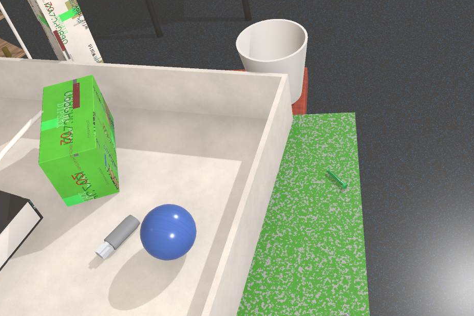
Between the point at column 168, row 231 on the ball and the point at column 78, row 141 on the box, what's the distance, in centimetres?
15.5cm.
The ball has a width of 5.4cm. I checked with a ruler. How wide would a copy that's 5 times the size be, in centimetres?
27cm.
